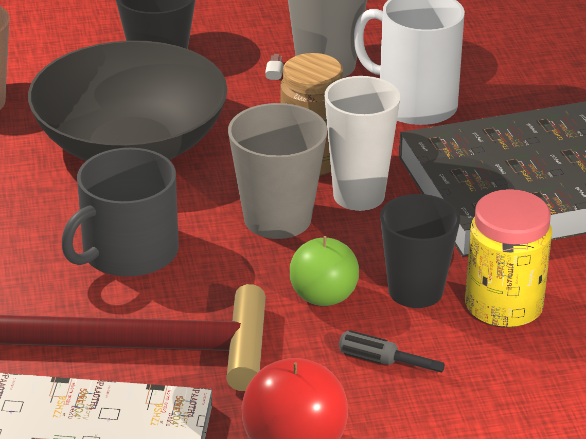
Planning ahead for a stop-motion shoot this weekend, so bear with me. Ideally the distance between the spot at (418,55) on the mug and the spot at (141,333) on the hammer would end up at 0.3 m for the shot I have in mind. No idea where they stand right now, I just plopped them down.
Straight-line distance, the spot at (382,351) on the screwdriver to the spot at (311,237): 0.19 m.
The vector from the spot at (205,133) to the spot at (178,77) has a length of 0.12 m.
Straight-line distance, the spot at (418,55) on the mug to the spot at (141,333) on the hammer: 0.44 m.
